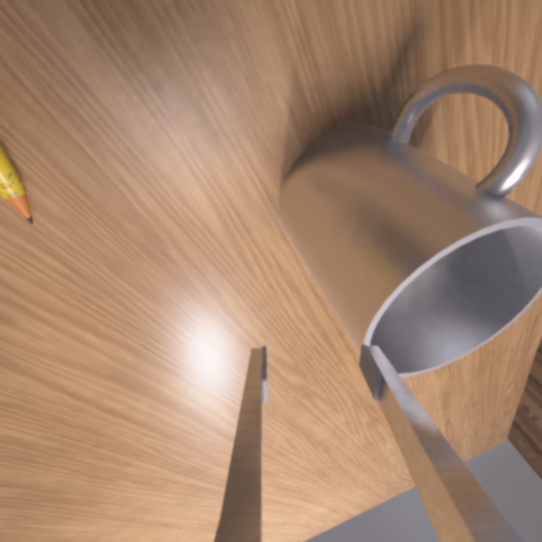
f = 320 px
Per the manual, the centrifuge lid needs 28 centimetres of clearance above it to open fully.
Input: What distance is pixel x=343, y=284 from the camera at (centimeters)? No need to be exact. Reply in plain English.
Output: The depth is 13 centimetres.
